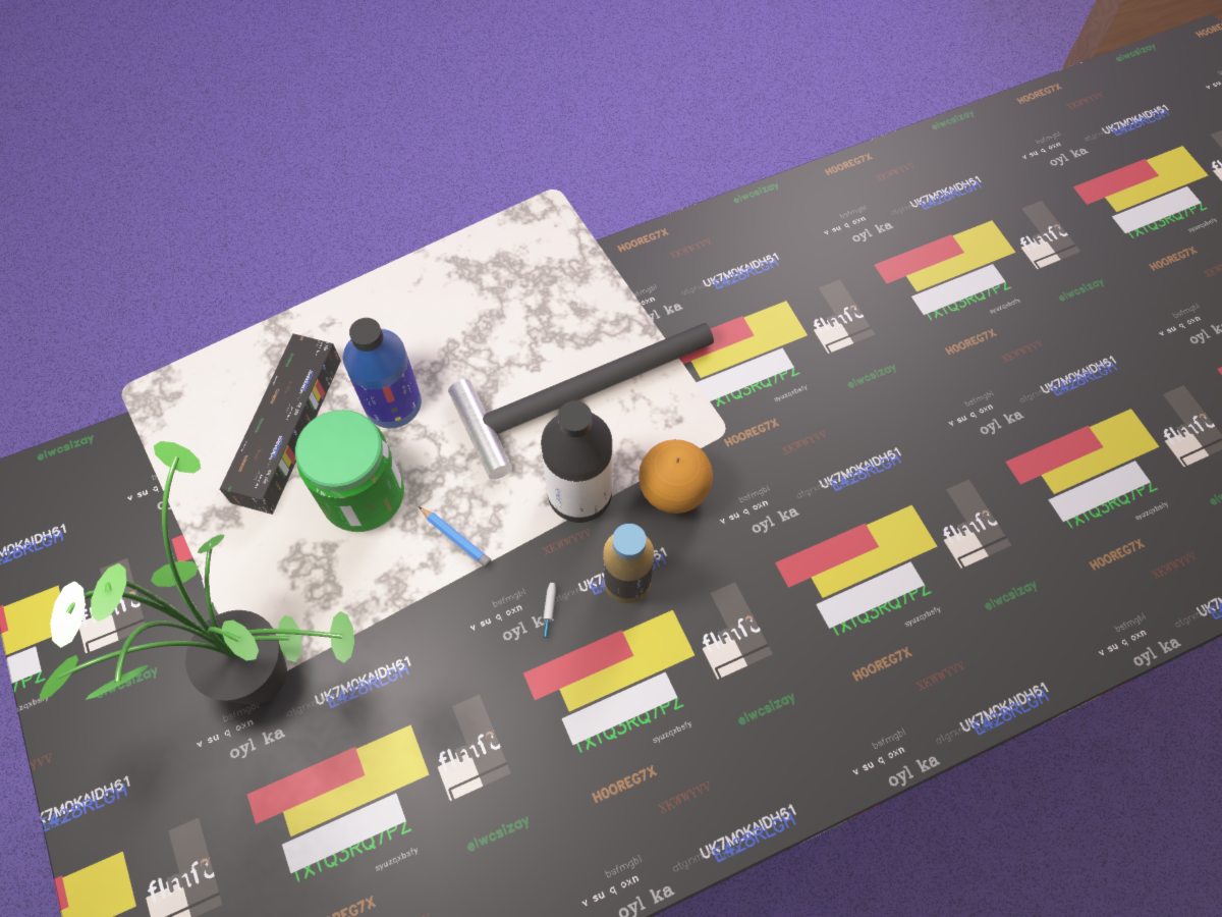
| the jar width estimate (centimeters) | 8.2 |
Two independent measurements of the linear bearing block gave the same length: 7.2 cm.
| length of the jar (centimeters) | 12.8 |
